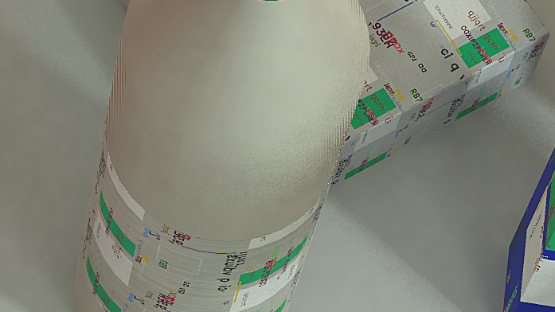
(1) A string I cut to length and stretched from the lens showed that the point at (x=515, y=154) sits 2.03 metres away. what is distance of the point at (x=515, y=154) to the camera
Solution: 2.03 metres
